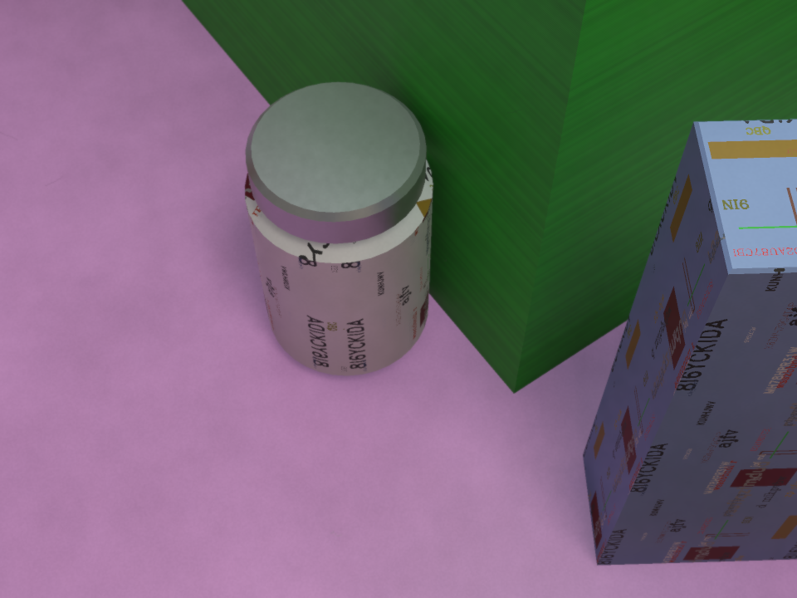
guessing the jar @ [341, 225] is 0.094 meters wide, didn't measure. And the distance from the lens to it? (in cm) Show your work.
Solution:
Physical span ≈ 5.7 cm
Edge pixels: (251, 227), (430, 231)
Span in pixels = sqrt((430 - 251)^2 + (231 - 227)^2) = 179 px
Focal length ≈ 1100 px
Depth = focal length * physical span / span in pixels = 1100 * 5.7 / 179 = 35.0 cm
